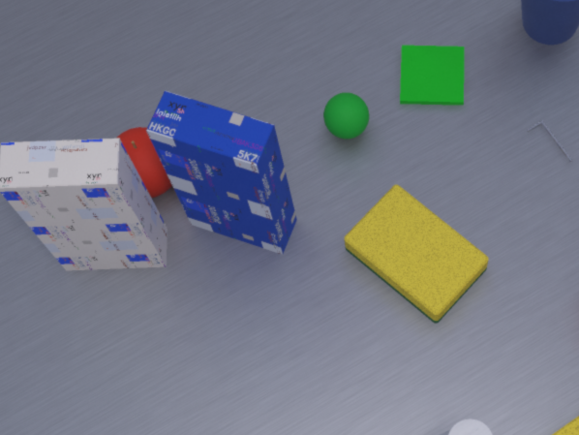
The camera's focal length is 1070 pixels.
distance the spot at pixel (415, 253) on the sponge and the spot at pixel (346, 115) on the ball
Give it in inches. 5.7 in
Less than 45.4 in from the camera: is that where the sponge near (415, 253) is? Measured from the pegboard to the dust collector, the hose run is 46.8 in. yes
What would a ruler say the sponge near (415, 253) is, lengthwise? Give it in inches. 4.6 in
